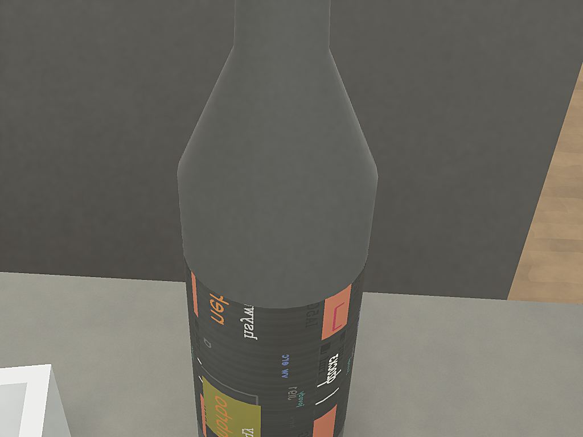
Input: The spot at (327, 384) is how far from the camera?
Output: Estimated at 0.32 m.
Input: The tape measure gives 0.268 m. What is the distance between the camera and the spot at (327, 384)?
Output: You said it's 0.268 m.
